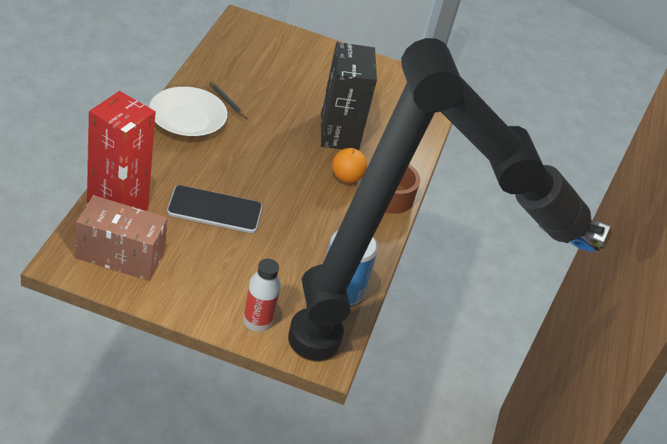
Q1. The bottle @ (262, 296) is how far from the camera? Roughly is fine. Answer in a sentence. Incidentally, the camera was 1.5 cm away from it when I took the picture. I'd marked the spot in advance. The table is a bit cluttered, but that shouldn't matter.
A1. Roughly 1.5 m. The 1.5 cm figure must have the wrong number or unit.

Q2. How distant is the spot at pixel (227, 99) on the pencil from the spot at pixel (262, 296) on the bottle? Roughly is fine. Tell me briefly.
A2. About 0.6 m, straight-line.

